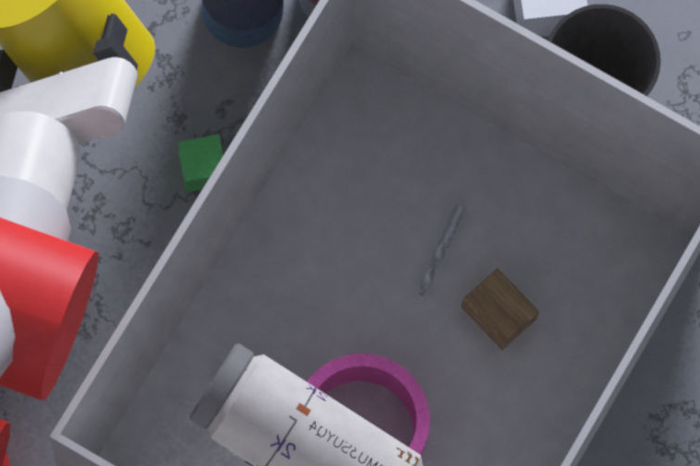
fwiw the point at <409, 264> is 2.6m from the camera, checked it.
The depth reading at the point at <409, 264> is 2.6m.
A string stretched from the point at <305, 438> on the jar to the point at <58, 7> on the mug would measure 0.3m.
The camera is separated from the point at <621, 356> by 2.6m.
